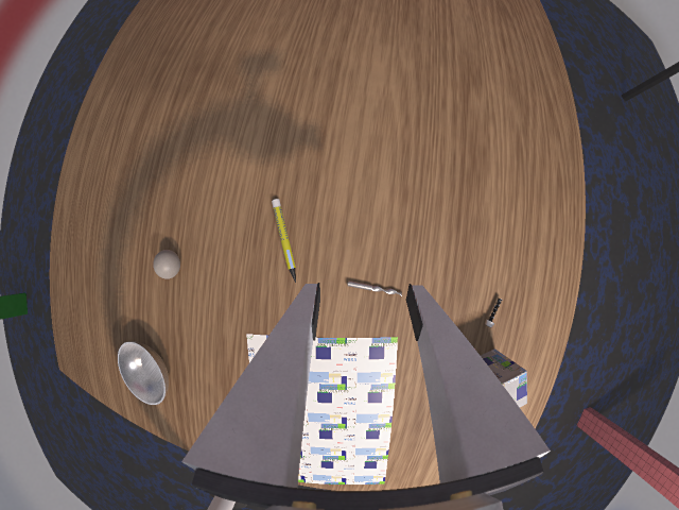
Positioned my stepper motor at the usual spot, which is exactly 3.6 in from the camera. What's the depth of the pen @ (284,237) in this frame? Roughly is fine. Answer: Roughly 13 in.
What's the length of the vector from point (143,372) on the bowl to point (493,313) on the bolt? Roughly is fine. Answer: Around 23 in, point to point.
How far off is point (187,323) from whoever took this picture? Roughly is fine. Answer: I'd estimate 14 in.
